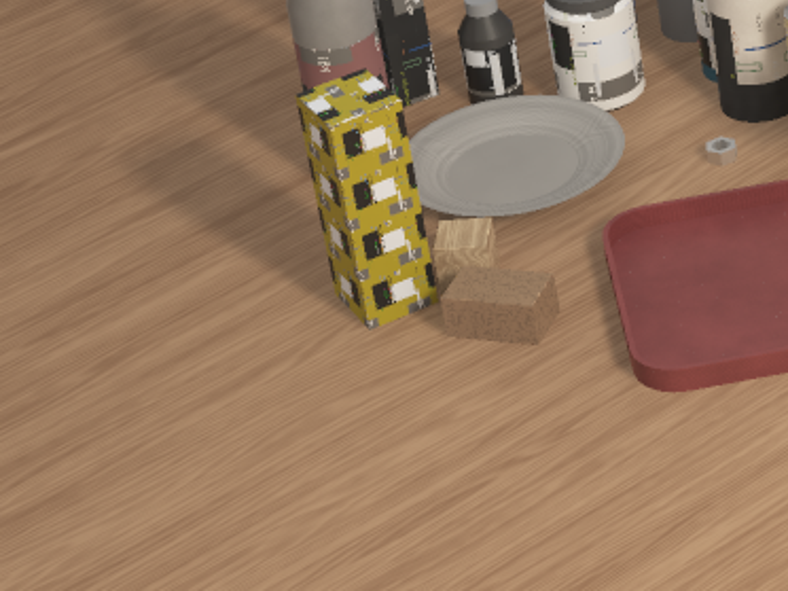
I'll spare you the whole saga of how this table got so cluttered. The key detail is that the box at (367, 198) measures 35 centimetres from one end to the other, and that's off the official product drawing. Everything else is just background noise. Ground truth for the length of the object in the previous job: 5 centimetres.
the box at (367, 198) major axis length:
35 centimetres
